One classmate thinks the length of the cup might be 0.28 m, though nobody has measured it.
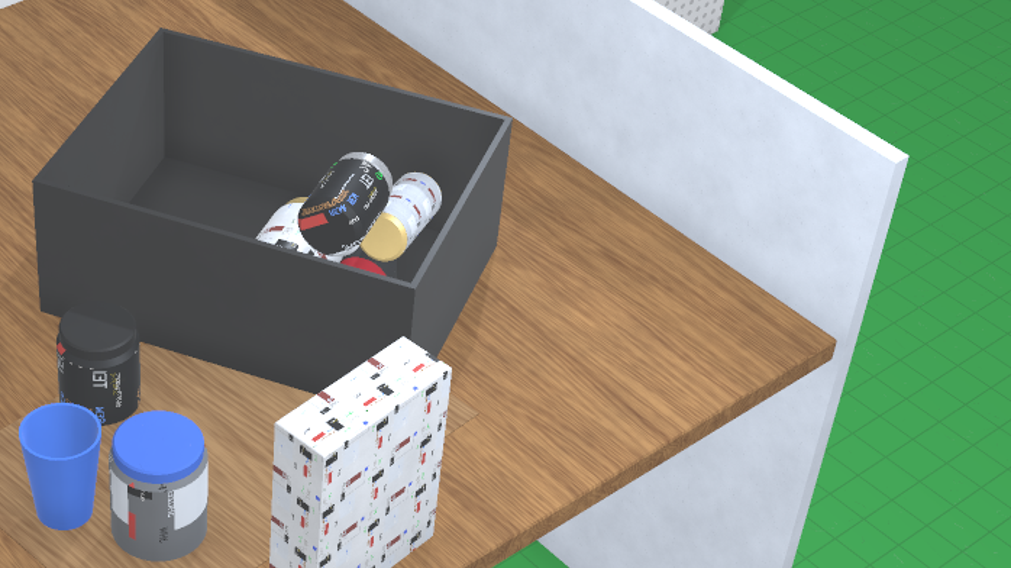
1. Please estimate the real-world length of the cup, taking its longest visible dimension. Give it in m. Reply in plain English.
Maybe 0.12 m.
